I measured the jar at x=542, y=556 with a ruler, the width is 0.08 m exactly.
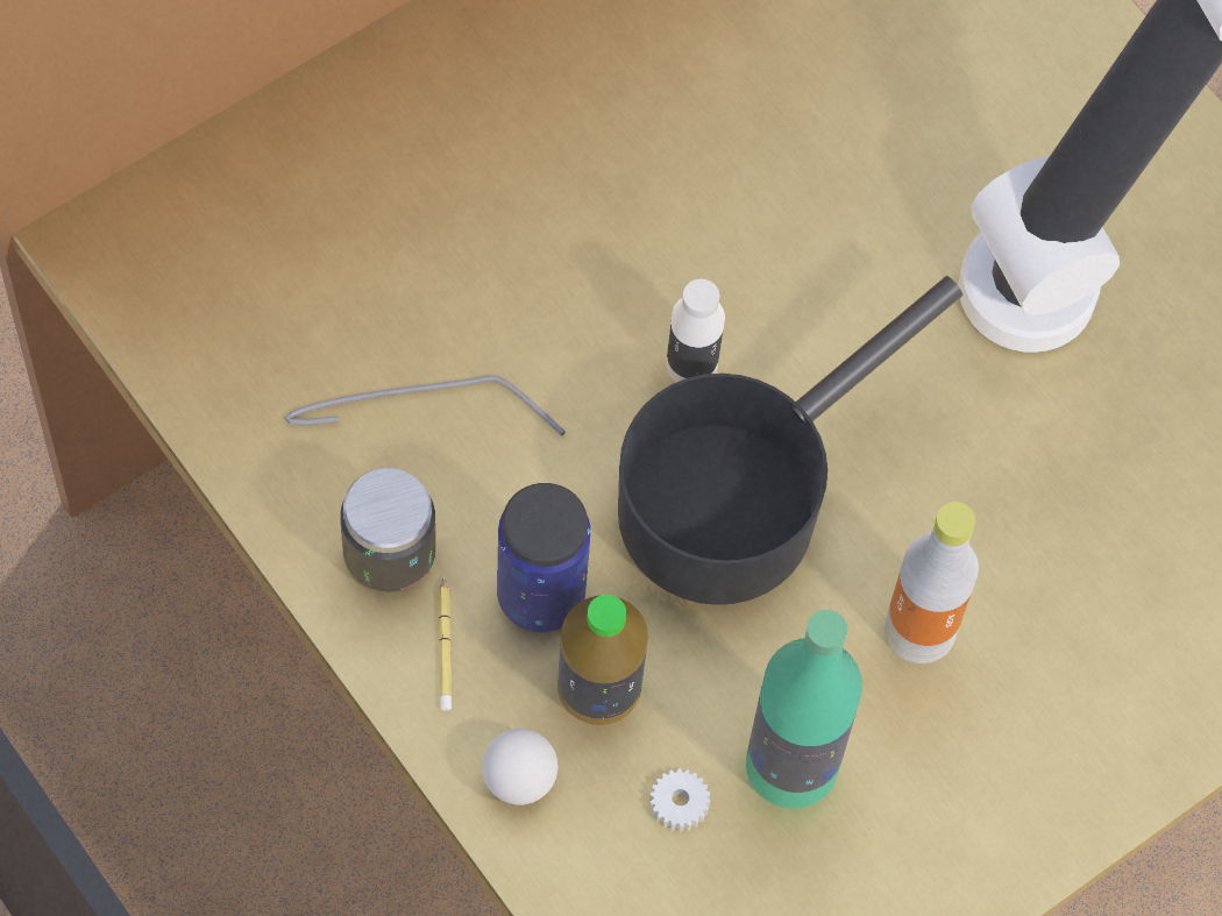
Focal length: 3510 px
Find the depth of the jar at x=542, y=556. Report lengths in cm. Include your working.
True span = 8.0 cm (as stated)
Edge pixels: (498, 555), (588, 559)
Span in pixels = √((588 − 498)² + (559 − 555)²) = 90 px
Distance from the camera = focal length × true span ÷ span in pixels = 3510 × 8.0 ÷ 90 = 312.0 cm
